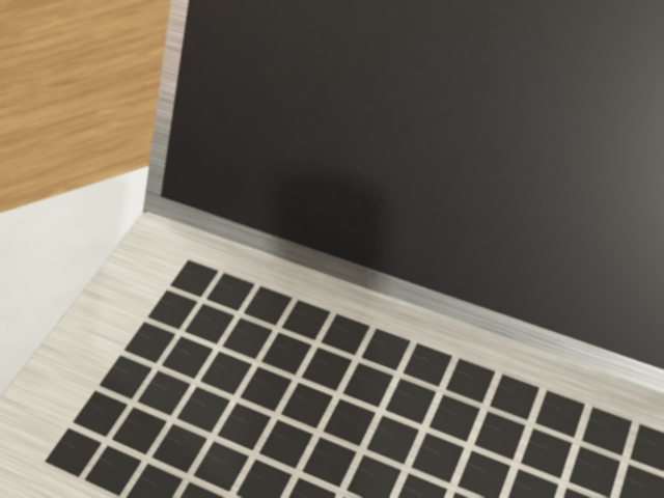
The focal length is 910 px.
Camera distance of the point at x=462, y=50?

0.364 m

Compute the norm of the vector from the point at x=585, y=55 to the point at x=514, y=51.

0.027 m

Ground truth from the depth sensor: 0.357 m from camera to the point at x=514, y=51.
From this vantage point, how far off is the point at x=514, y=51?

0.357 m

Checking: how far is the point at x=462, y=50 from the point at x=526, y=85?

0.03 m

